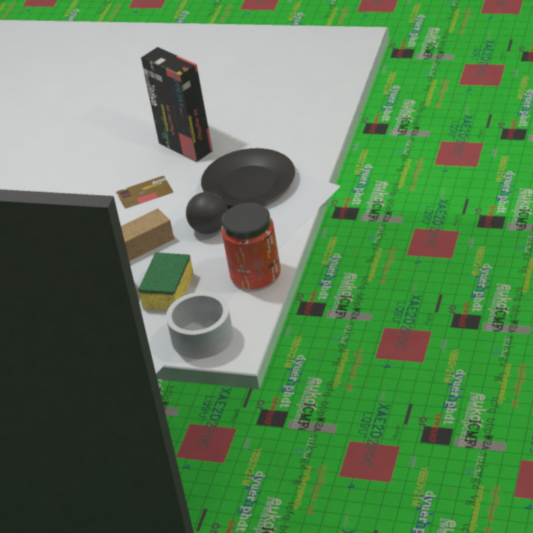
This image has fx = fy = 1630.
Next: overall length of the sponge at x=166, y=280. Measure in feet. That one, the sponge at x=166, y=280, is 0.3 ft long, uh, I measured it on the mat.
0.3 ft

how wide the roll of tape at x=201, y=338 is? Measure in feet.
0.3 ft

